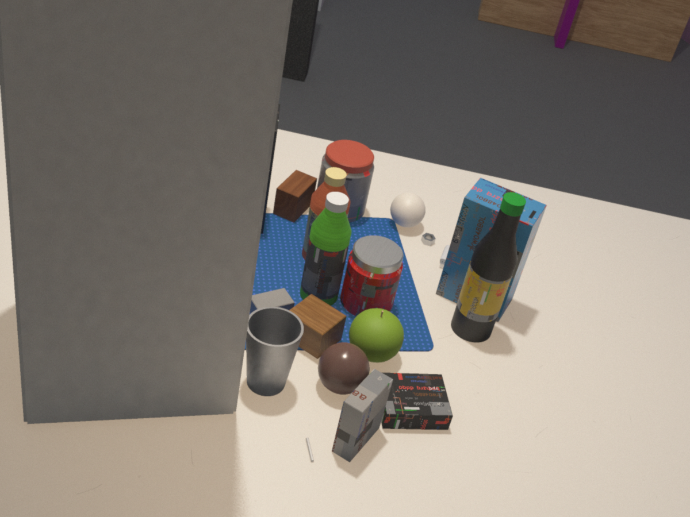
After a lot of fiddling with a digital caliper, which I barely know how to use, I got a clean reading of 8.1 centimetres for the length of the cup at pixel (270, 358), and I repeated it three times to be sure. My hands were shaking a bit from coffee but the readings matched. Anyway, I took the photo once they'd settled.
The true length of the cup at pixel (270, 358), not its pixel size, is 8.1 centimetres.
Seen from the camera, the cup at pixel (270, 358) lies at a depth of 82 centimetres.
